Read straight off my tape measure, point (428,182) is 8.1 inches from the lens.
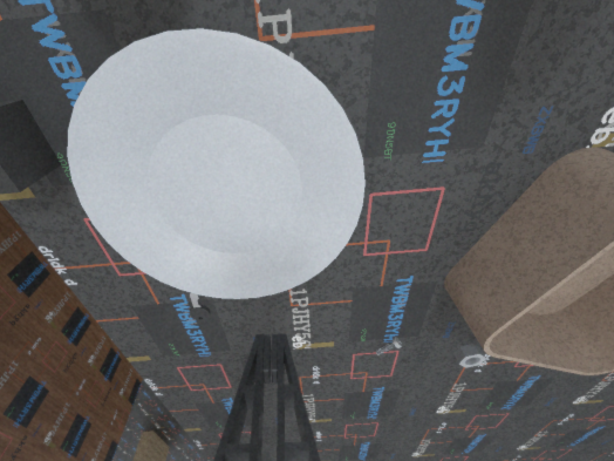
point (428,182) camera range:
8.1 inches
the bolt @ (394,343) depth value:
11.9 inches
